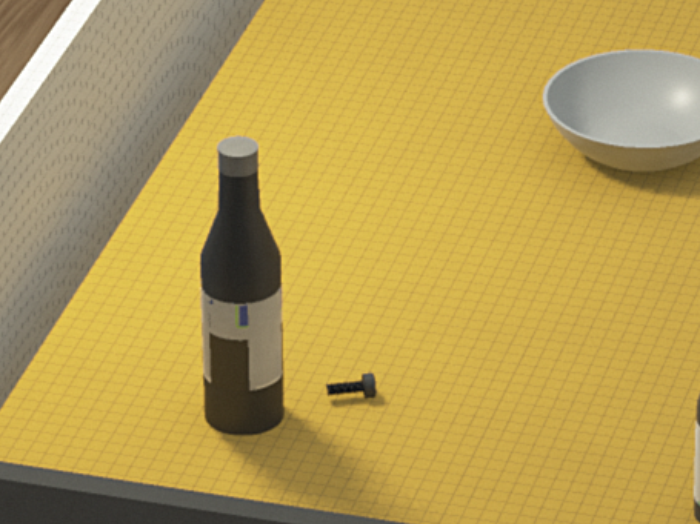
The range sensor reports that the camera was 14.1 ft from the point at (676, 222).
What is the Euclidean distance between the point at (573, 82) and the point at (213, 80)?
1 ft
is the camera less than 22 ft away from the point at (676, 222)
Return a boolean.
True
